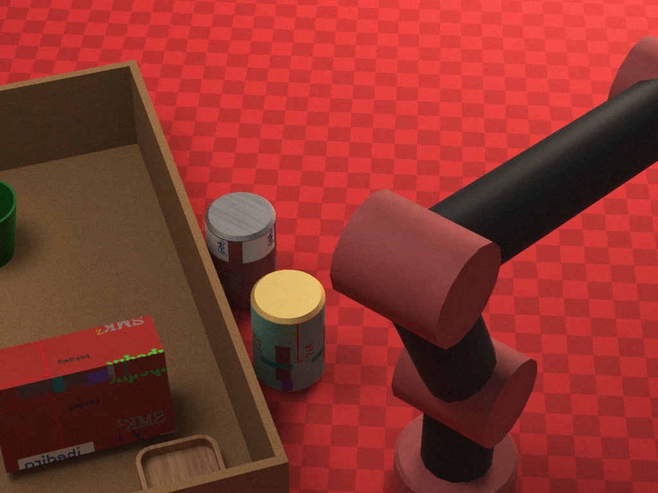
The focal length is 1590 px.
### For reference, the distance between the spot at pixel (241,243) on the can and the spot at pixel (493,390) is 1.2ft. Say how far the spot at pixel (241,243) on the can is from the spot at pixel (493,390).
1.2ft

